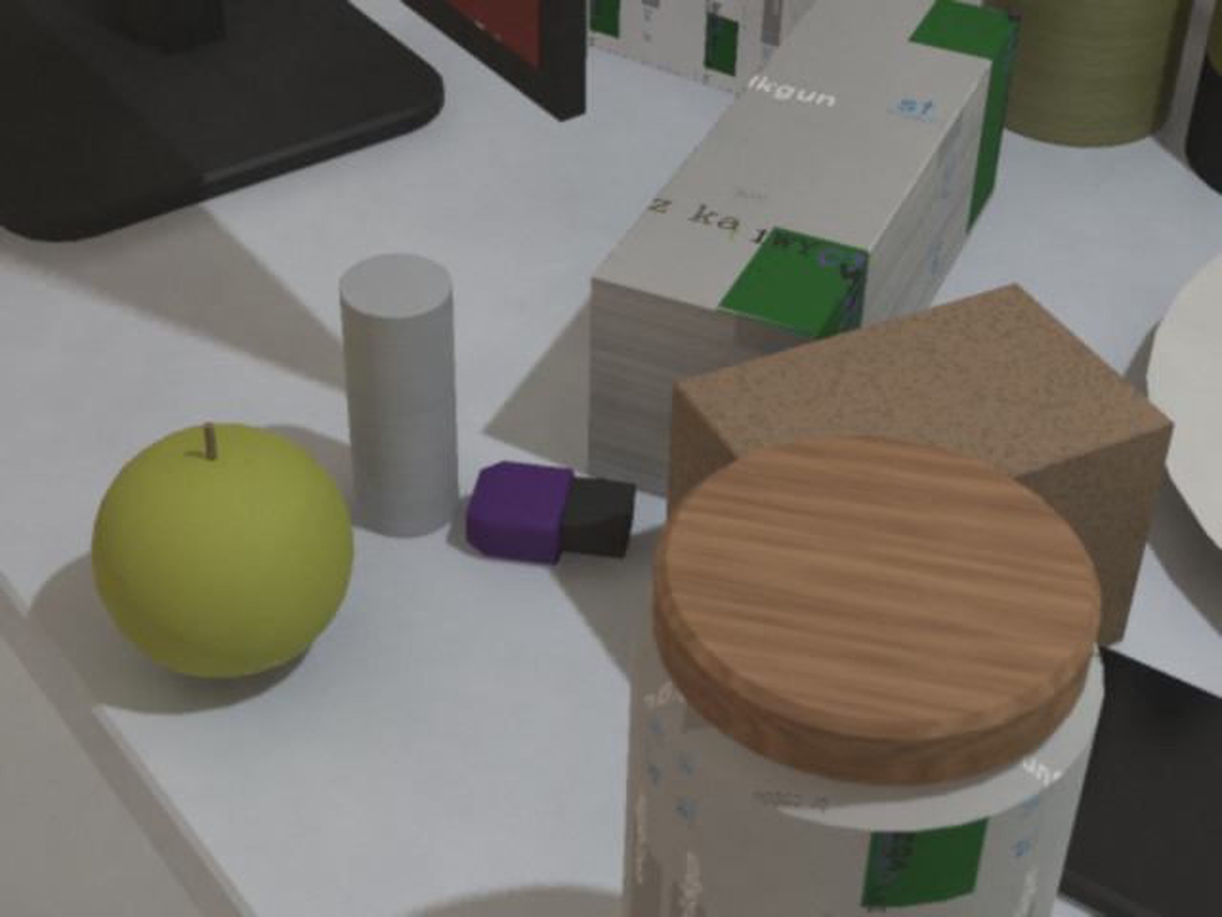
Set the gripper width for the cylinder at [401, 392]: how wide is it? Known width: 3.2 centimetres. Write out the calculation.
Physical span = 3.2 cm (given)
There's nothing to calculate: the width is 3.2 cm.
